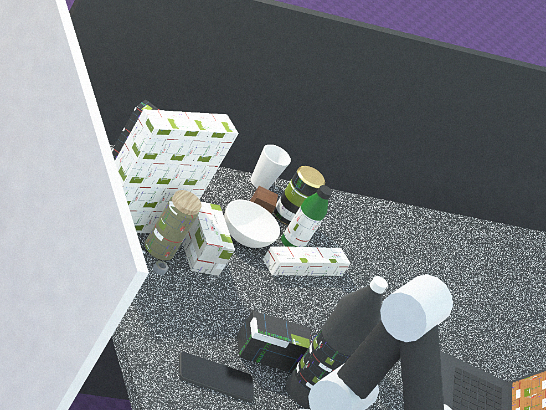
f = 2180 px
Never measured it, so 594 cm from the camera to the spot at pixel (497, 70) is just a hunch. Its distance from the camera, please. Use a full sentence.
The depth of the spot at pixel (497, 70) is 499 cm.

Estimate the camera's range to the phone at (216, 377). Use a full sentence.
Seen from the camera, the phone at (216, 377) lies at a depth of 415 cm.

